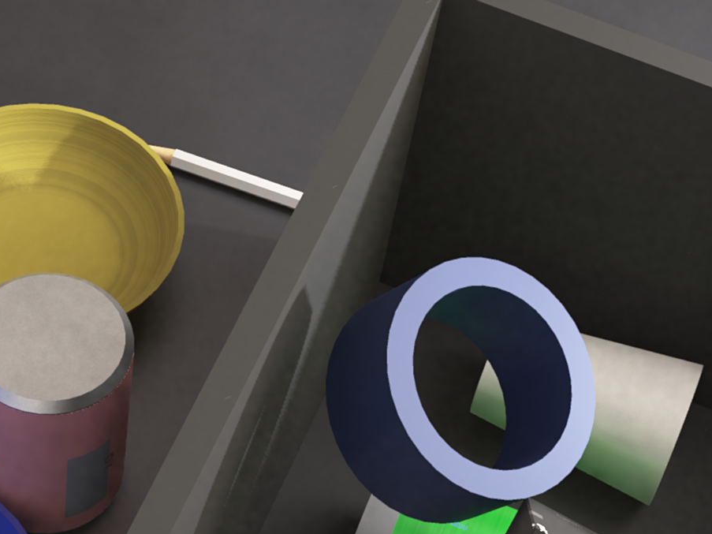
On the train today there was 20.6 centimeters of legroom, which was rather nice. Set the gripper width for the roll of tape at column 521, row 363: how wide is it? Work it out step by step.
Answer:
Distance ≈ 97.2 cm
Edge pixels: (341, 453), (580, 334)
Apparent size = √((580 − 341)² + (453 − 334)²) = 267 px
Focal length ≈ 2400 px
Real size = distance × apparent size ÷ focal length = 97.2 × 267 ÷ 2400 = 10.8 cm
